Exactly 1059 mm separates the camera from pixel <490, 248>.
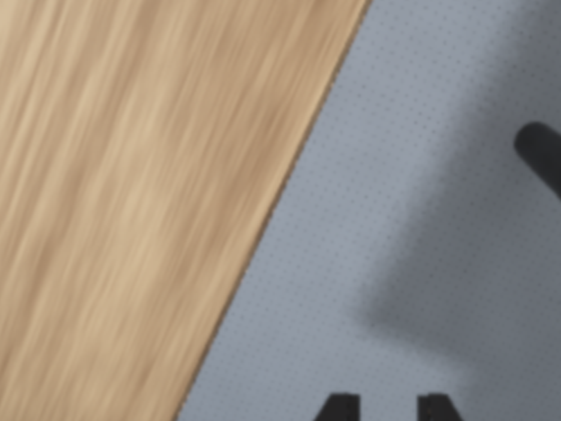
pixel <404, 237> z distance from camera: 1086 mm
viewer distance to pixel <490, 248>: 1059 mm
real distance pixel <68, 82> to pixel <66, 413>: 145 mm
